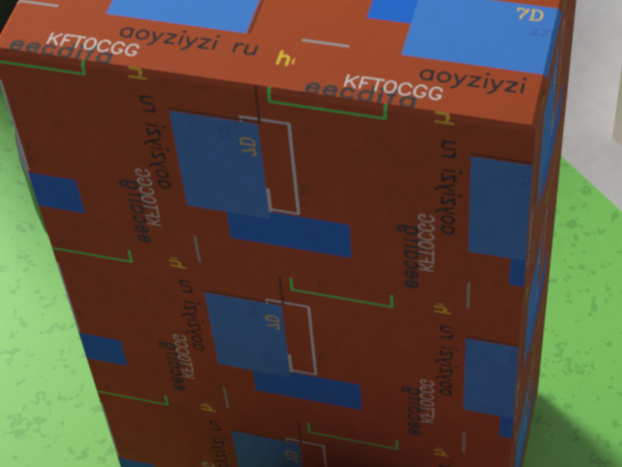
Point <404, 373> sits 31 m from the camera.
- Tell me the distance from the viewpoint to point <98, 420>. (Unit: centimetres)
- 40.7 centimeters.
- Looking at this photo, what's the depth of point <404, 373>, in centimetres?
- It looks closer to 30.9 centimeters, so I'd double-check that 31 m.
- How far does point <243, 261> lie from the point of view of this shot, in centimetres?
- 29.3 centimeters.
